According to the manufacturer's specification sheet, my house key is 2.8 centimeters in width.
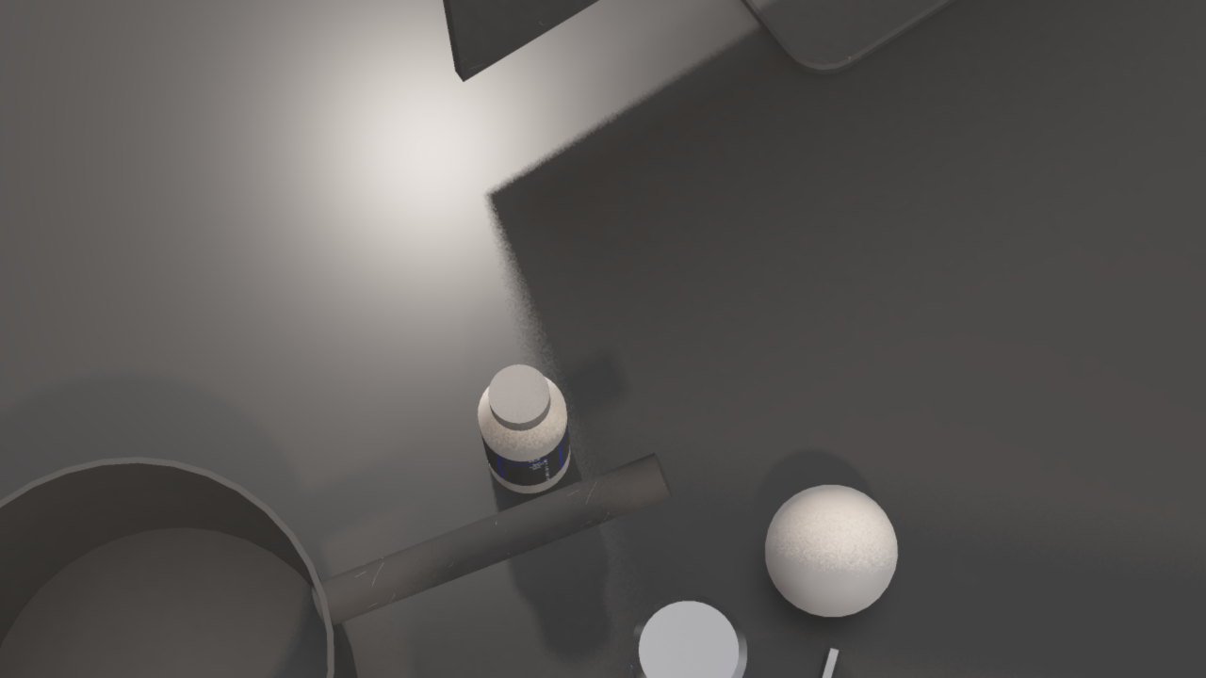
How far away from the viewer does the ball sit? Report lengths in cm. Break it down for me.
Actual size ≈ 6.5 cm
Endpoints: (765, 550), (897, 550)
Size in the image = 897 - 765 = 132 px
Focal length ≈ 2070 px
Depth = focal length × actual size / size in the image = 2070 × 6.5 / 132 = 101.9 cm
